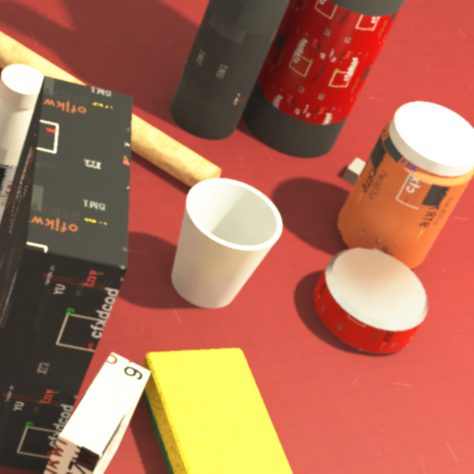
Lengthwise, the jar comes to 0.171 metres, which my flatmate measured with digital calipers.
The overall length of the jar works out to 0.171 metres.
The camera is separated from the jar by 1.485 metres.
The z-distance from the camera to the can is 1.457 metres.
